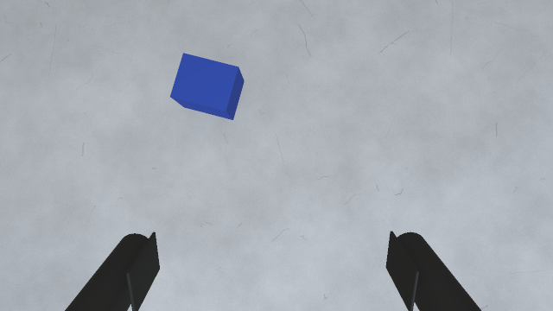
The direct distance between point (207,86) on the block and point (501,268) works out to 23.5 cm.
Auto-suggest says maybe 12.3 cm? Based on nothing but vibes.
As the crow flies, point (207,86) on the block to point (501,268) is 23.5 cm.
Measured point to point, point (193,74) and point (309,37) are 9.2 cm apart.
